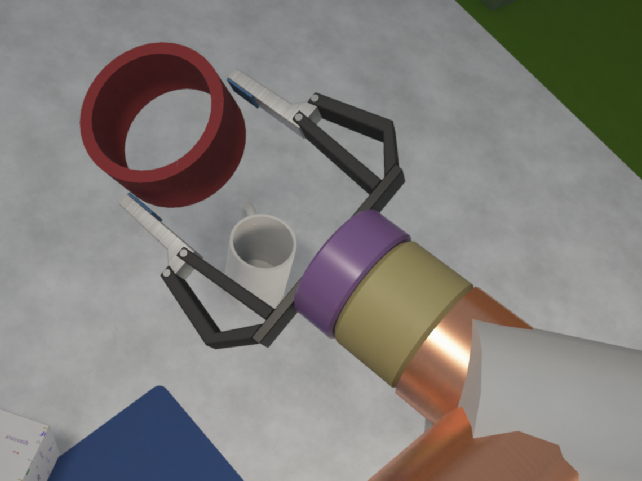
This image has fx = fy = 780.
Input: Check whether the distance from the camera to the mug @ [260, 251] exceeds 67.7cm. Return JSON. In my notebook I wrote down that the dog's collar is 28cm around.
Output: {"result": true}
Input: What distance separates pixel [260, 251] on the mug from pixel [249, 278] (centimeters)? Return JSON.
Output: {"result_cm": 7.7}
